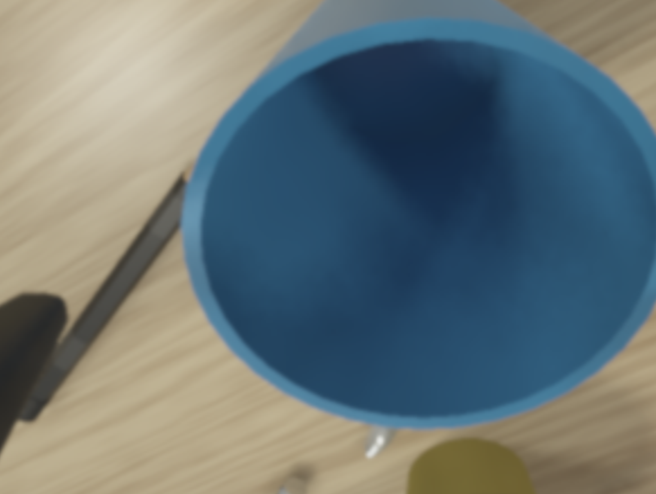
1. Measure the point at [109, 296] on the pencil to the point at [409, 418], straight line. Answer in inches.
5.2
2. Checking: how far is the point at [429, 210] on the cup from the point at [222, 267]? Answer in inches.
2.7
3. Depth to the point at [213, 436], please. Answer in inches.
11
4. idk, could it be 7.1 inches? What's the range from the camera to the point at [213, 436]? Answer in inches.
11
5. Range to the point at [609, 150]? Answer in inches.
4.6
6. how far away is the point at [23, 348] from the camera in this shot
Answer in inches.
3.6
